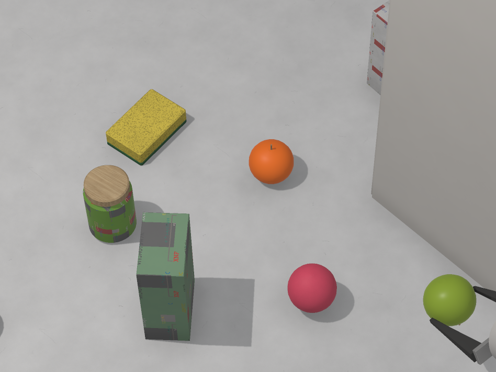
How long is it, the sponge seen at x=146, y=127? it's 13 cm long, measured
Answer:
13 cm.
